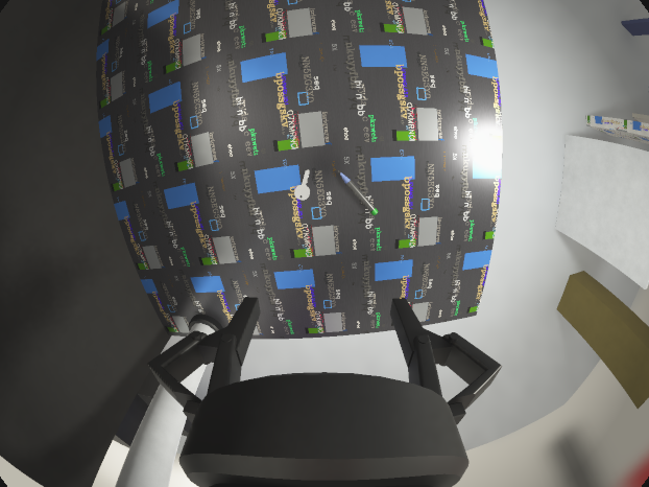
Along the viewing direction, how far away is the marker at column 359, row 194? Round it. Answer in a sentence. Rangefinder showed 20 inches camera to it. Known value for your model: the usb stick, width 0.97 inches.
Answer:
That's given as 20 inches.
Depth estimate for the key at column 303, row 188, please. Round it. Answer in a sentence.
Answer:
It's 20 inches away.
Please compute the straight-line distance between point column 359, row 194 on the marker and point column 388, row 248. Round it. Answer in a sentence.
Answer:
I get 6 inches.
